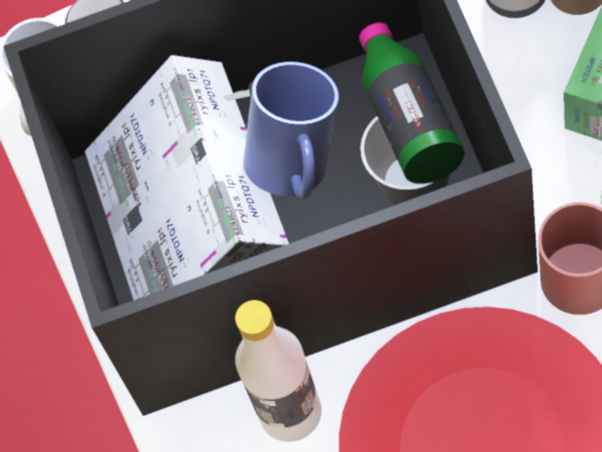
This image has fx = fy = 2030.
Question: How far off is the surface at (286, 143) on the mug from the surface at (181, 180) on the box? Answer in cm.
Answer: 13 cm.

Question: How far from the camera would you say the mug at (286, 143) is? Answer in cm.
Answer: 180 cm.

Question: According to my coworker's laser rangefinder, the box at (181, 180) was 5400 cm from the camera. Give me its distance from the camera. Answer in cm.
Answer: That 5400 cm doesn't fit this picture. I'd estimate 188 cm.

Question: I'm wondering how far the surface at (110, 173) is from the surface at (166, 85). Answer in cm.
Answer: 12 cm.

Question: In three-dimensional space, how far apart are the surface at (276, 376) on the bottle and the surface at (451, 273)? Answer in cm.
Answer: 21 cm.

